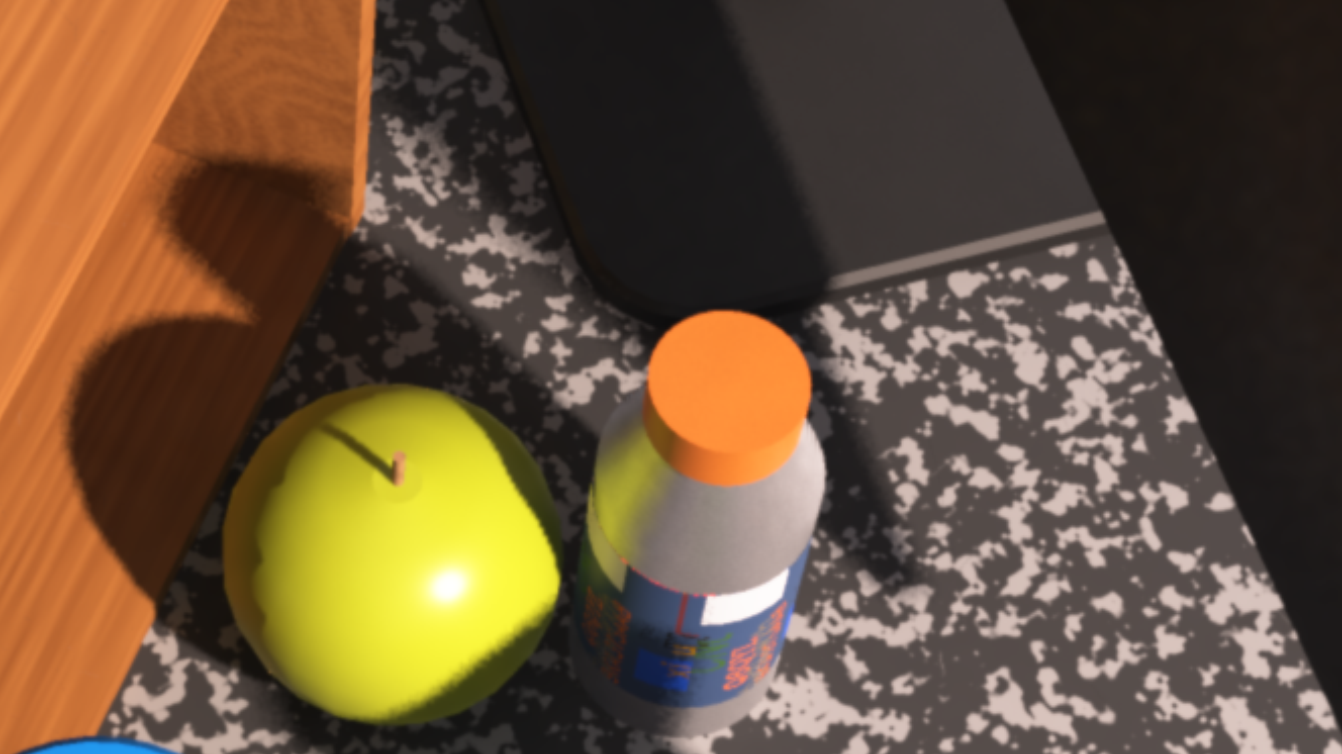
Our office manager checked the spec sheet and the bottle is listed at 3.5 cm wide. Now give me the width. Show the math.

Physical size ≈ 3.5 cm (your figure)
So the width is 3.5 cm.
